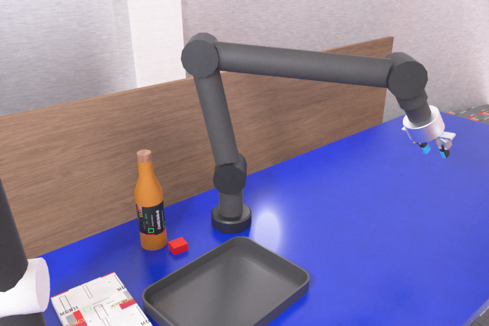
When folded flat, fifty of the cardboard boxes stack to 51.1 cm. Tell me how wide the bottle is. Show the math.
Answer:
Depth ≈ 97.3 cm
Endpoints: (135, 201), (163, 198)
Span in the image = √((163 − 135)² + (201 − 198)²) = 28 px
Focal length ≈ 450 px
True span = depth × span in the image ÷ focal length = 97.3 × 28 ÷ 450 = 6.1 cm
